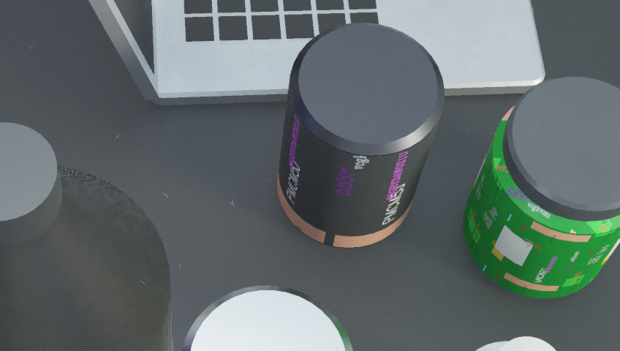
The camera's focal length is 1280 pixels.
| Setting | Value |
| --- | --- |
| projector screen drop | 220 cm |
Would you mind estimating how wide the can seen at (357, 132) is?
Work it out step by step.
Distance ≈ 61.7 cm
Edge pixels: (284, 126), (430, 144)
Apparent span = √((430 − 284)² + (144 − 126)²) = 147 px
Actual span = distance × apparent span / focal length = 61.7 × 147 / 1280 = 7.1 cm
